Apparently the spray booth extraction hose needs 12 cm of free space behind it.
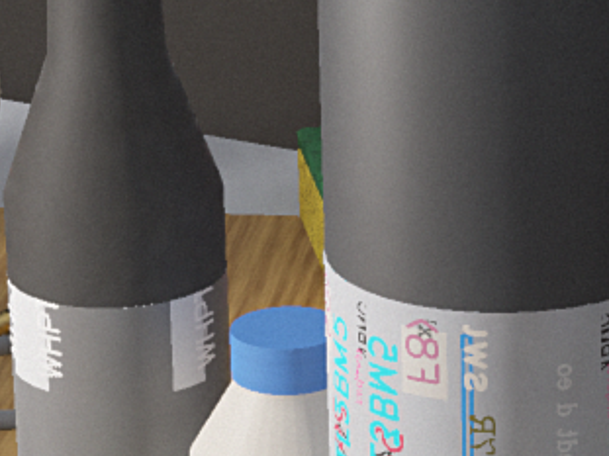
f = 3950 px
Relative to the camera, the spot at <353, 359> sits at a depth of 96 cm.
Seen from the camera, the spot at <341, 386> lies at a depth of 97 cm.
